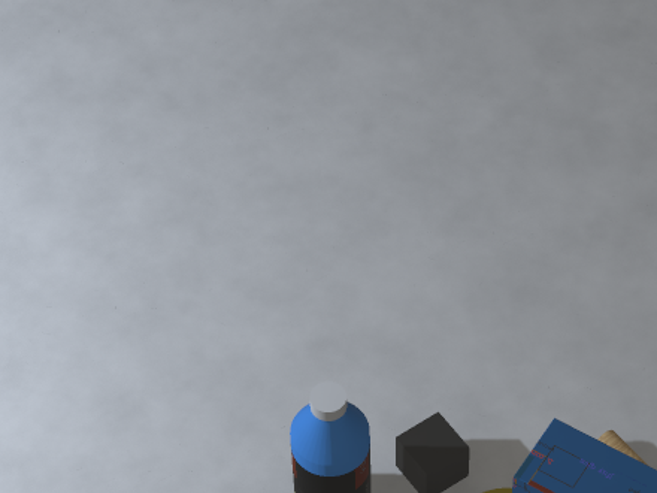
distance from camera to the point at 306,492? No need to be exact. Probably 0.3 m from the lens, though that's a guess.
roughly 1.7 m
